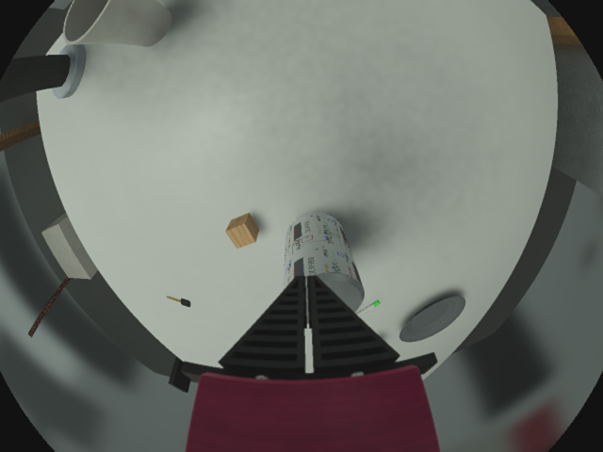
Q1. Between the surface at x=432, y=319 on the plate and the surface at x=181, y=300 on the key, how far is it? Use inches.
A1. 22.2

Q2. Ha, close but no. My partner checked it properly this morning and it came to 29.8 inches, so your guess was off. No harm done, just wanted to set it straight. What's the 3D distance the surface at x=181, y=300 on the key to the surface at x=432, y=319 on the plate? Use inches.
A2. 29.8

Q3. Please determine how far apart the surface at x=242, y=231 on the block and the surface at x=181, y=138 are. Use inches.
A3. 6.9

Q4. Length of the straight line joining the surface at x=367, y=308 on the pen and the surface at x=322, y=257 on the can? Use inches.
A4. 12.5

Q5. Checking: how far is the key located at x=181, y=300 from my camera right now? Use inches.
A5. 17.6

